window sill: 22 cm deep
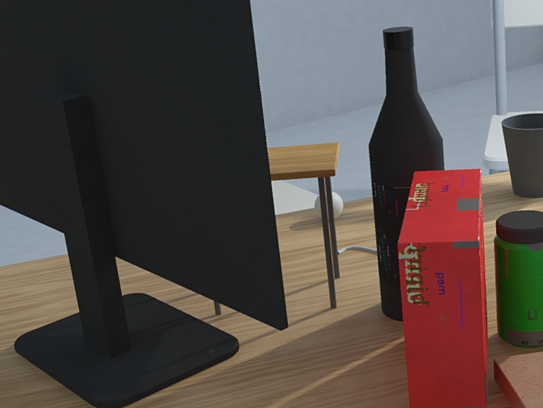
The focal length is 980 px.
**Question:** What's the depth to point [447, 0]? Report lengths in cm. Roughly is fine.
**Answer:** 487 cm

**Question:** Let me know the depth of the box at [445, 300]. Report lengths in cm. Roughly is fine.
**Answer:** 79 cm

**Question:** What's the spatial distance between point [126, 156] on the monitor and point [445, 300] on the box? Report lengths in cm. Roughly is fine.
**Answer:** 32 cm

